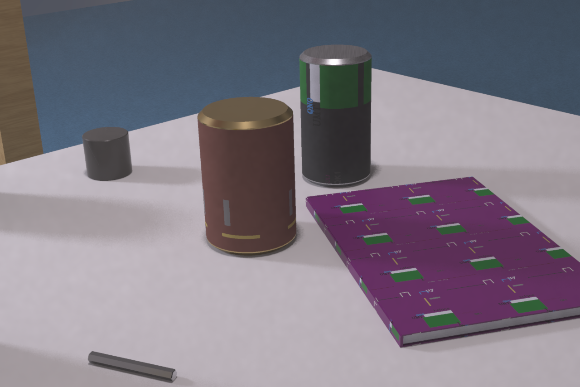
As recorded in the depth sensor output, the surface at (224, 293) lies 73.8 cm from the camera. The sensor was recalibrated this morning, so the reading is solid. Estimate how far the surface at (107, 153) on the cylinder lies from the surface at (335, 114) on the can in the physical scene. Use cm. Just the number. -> 28.1
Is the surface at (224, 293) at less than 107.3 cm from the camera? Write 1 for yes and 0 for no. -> 1
